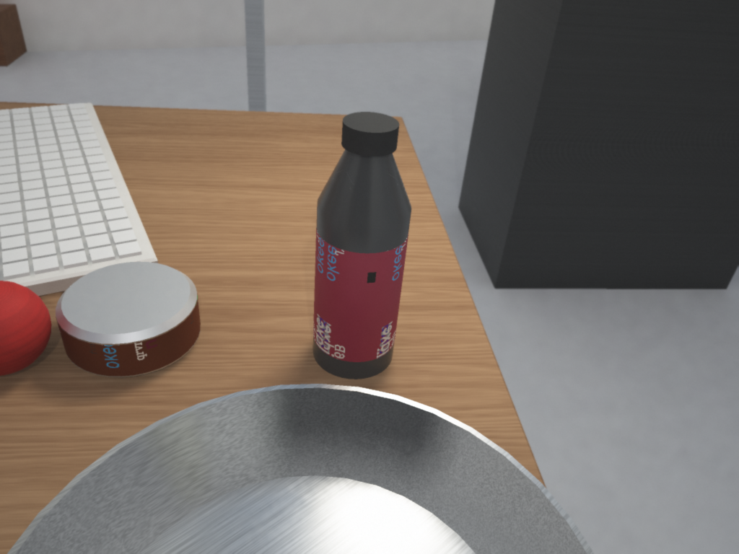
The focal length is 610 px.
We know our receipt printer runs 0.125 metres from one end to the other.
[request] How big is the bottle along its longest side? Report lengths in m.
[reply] 0.166 metres
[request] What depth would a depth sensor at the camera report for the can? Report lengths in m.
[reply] 0.369 metres
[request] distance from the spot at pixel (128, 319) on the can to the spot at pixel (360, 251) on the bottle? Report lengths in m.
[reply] 0.15 metres
